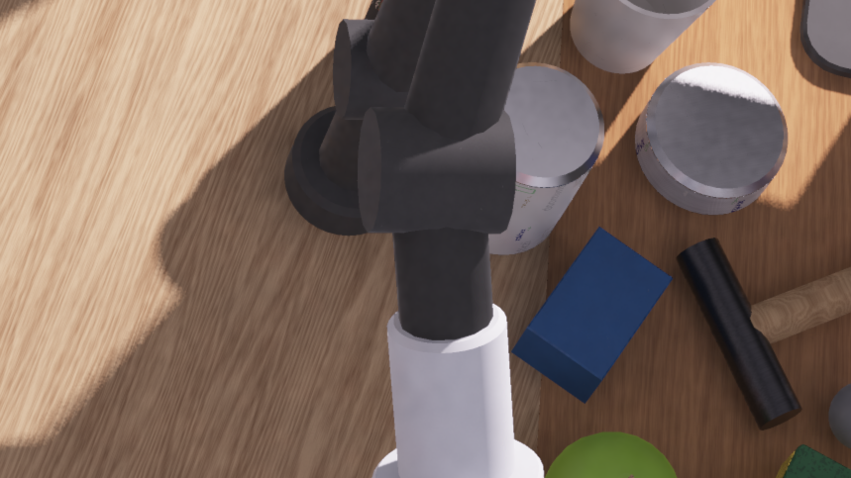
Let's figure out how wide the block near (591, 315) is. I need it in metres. Approx. 0.05 meters
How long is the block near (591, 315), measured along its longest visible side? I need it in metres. Approx. 0.09 meters
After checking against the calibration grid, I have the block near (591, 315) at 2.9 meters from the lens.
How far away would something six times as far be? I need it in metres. 17.4 meters
